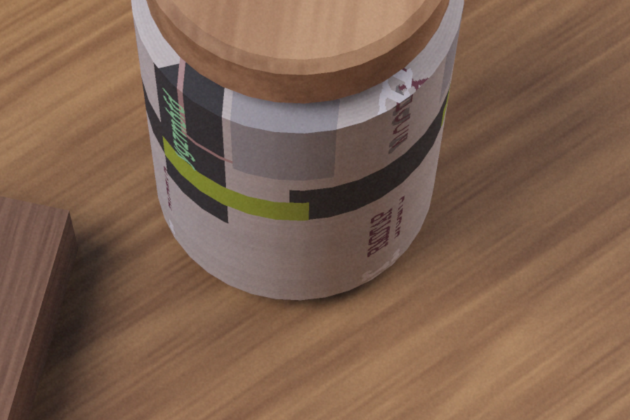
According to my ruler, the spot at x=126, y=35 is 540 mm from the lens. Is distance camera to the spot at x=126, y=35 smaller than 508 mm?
No
